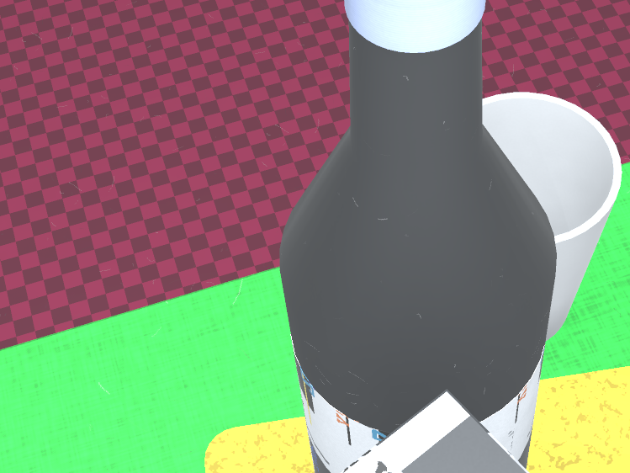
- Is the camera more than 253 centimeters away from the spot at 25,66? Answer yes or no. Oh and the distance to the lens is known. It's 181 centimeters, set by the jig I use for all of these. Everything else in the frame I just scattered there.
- no
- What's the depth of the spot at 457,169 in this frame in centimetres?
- 30 centimeters
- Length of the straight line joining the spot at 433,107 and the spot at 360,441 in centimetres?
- 13 centimeters
